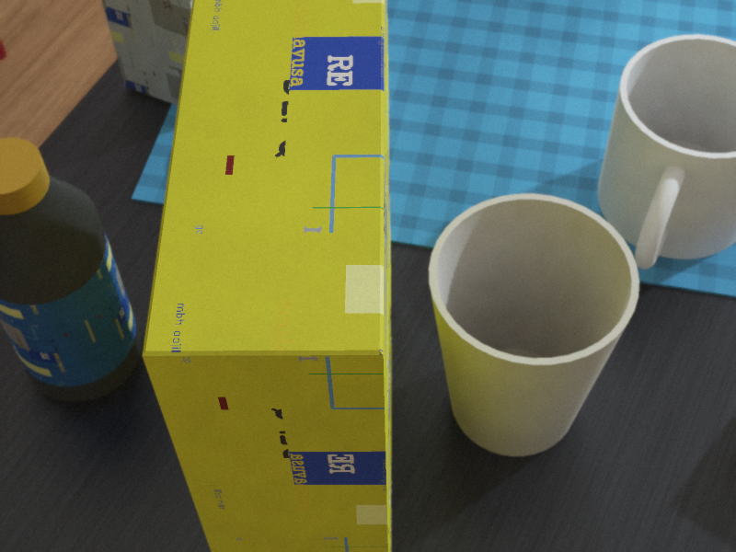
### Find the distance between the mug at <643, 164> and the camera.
0.564m

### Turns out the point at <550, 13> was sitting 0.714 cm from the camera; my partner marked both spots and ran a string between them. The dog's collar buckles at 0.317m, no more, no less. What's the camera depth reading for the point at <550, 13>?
About 0.714m, going by the photo. Is 0.714 cm a typo?

